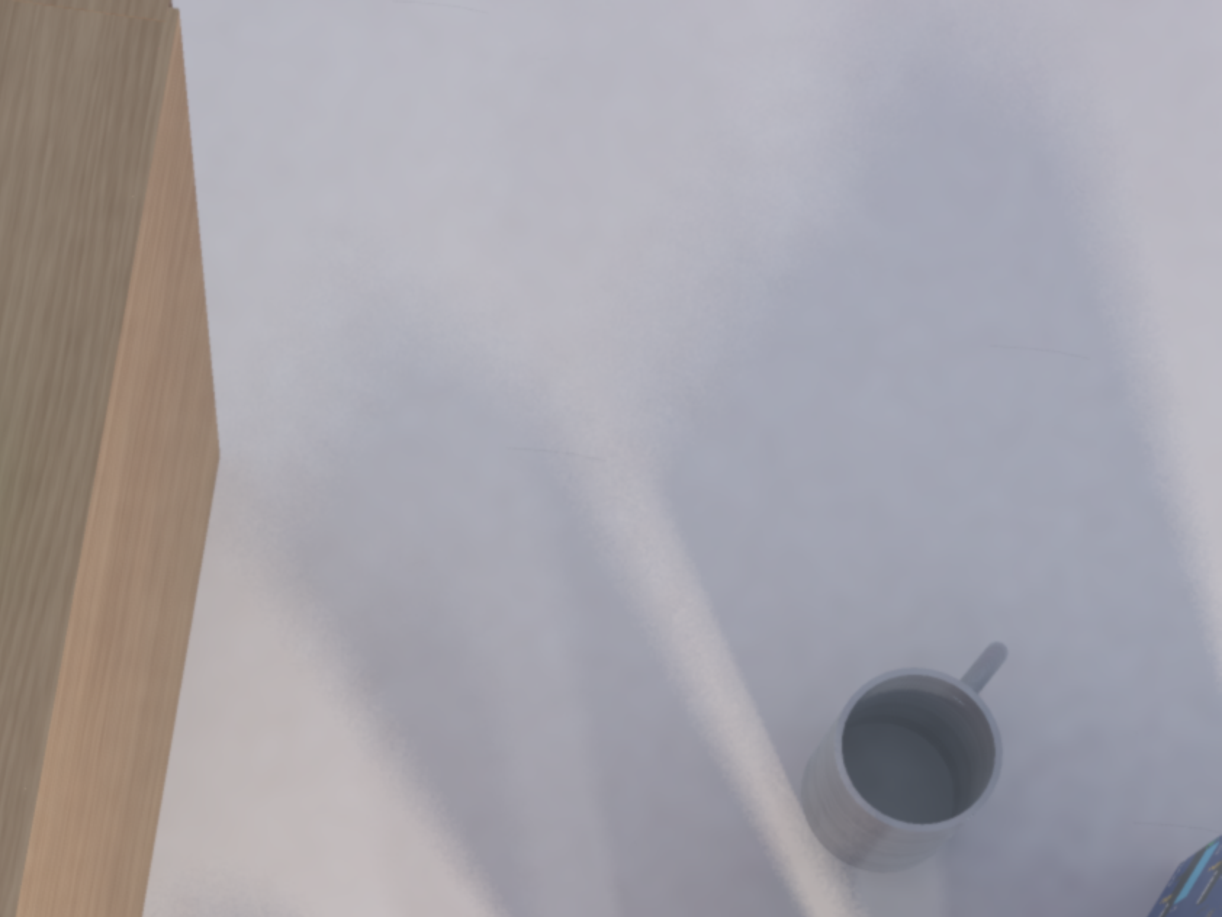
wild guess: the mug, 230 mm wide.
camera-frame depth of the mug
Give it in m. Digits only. 1.33
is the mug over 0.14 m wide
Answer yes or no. No
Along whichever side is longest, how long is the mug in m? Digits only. 0.11
